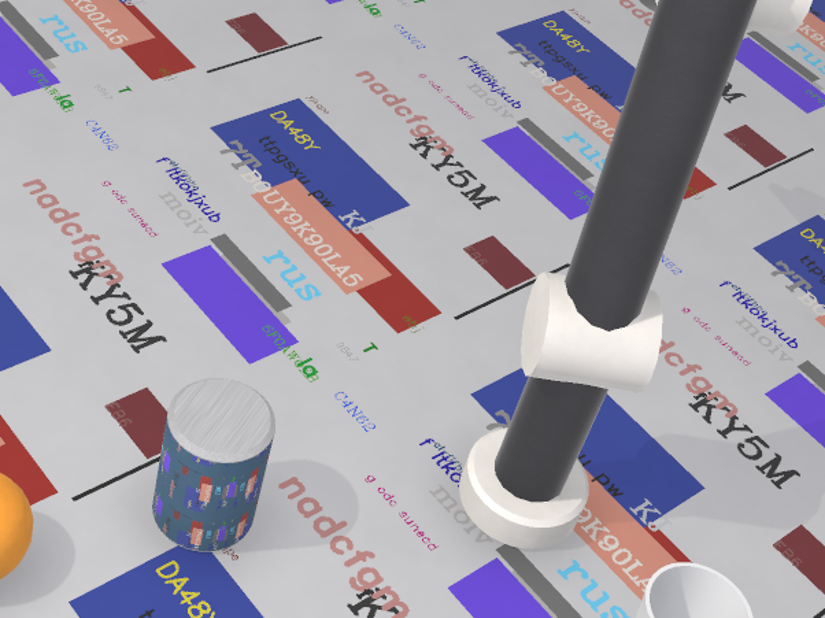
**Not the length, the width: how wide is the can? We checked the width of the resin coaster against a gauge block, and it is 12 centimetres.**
7.1 centimetres

